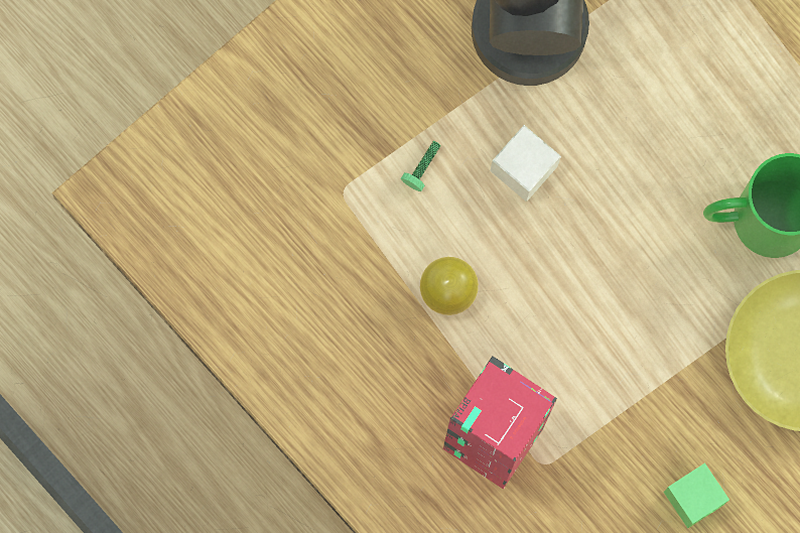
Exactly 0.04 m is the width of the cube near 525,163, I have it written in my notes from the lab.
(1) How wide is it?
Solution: 0.04 m.
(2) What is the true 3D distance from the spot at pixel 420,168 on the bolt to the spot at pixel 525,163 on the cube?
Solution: 0.08 m.
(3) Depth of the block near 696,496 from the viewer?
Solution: 2.28 m.
